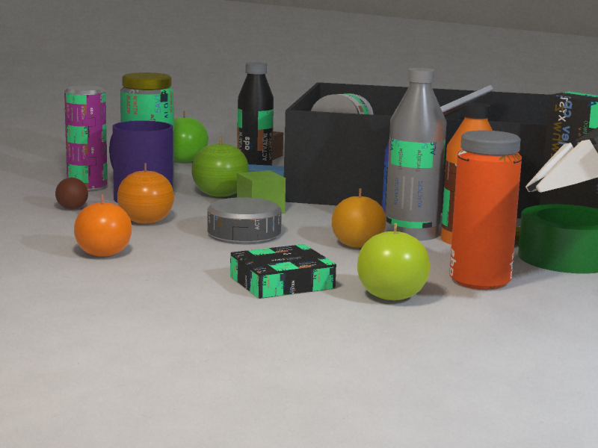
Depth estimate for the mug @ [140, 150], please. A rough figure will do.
137 cm
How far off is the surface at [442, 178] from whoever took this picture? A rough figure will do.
127 cm
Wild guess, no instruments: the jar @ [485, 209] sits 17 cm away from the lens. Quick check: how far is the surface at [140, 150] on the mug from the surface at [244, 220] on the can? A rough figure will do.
21 cm
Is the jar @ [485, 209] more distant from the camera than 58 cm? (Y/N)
Y
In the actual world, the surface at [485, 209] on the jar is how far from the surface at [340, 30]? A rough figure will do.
264 cm
